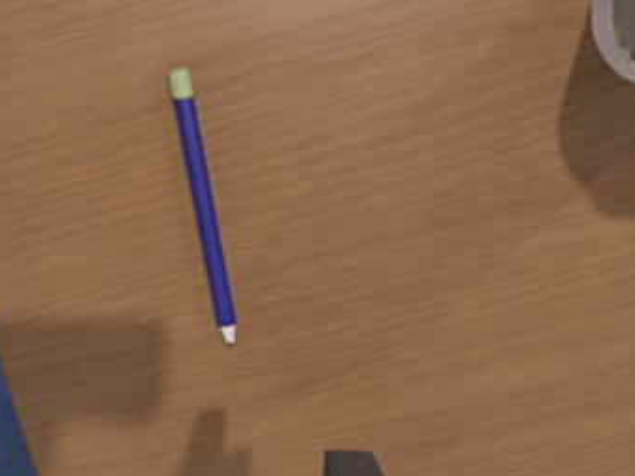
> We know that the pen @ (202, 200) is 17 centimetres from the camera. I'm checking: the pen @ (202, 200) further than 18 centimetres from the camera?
No
